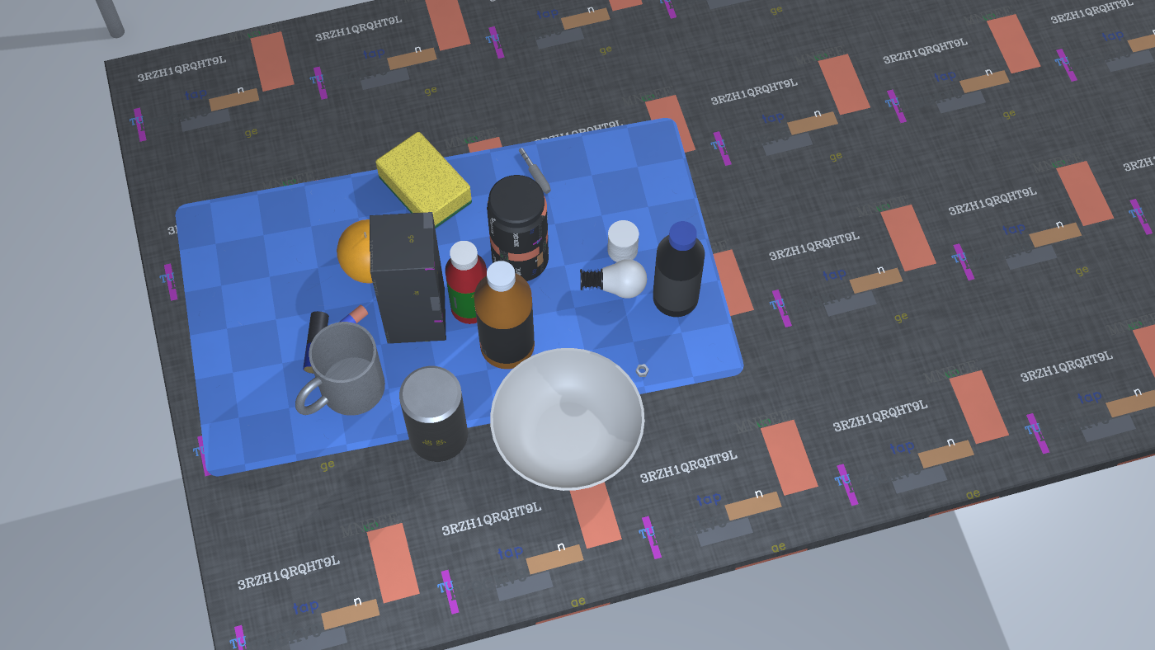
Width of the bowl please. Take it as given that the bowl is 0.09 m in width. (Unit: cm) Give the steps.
Real size ≈ 9.0 cm, as given
So the width is 9.0 cm.
